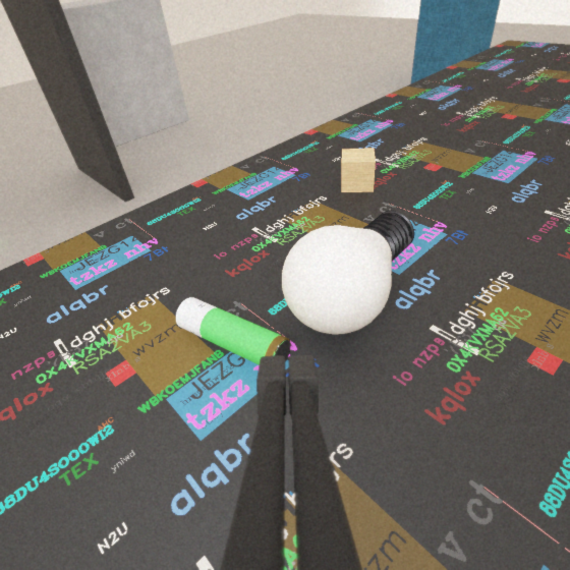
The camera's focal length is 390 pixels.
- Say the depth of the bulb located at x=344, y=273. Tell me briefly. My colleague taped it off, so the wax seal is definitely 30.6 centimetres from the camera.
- It's 17.7 centimetres away.
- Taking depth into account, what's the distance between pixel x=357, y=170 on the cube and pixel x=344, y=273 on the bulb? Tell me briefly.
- Around 16.7 centimetres.
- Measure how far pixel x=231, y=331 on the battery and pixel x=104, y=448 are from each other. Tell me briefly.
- Estimated: 7.8 centimetres.
